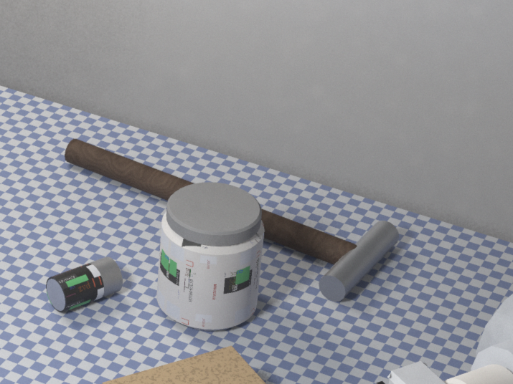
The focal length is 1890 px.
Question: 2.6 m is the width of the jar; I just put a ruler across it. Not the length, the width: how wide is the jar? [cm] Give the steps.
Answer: 2.6 m can't be right, so I'll go by the picture.
Depth ≈ 163.9 cm
Endpoints: (159, 252), (260, 260)
Span in the image = sqrt((260 - 159)^2 + (260 - 252)^2) = 101 px
Real span = depth * span in the image / focal length = 163.9 * 101 / 1890 = 8.8 cm
